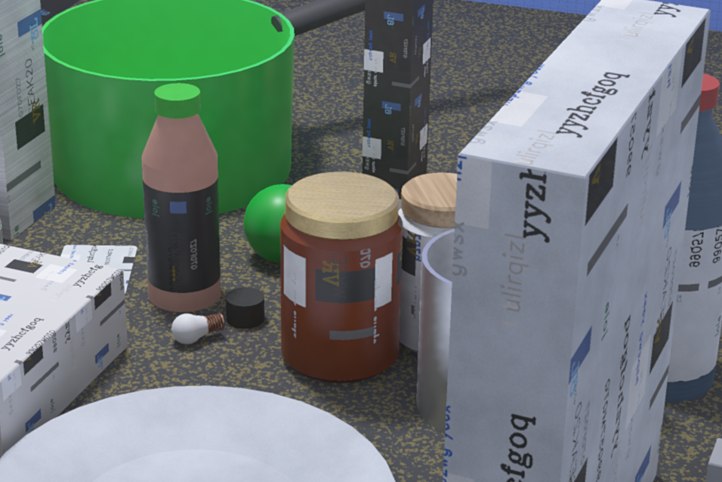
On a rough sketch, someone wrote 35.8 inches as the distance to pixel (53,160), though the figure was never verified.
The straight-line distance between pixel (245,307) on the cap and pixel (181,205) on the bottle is 3.2 inches.
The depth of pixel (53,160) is 52.3 inches.
